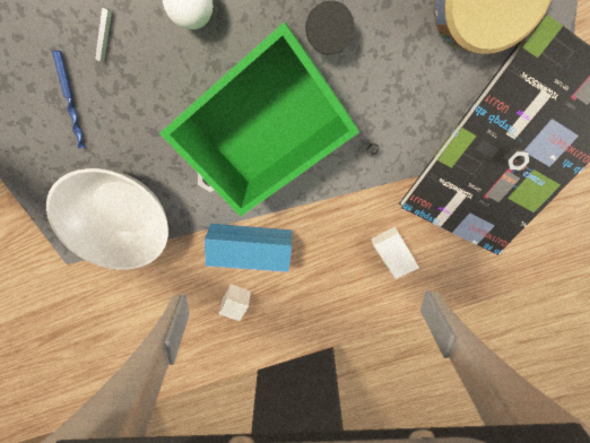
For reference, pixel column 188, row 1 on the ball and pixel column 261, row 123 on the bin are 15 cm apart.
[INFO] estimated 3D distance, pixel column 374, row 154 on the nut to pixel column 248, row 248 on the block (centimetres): 21
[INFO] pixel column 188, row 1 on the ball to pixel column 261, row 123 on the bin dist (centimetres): 15
